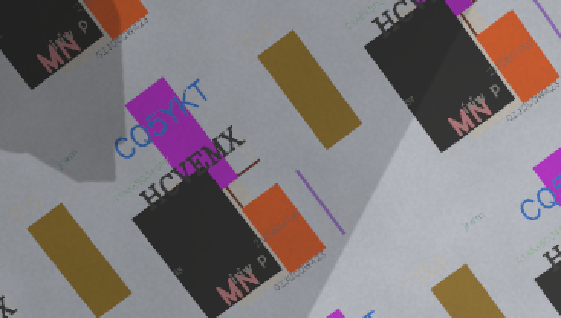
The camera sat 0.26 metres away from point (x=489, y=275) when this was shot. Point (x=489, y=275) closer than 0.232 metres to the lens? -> No
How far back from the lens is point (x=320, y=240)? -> About 0.266 metres
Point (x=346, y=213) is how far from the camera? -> About 0.264 metres
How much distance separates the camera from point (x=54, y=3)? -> About 0.271 metres
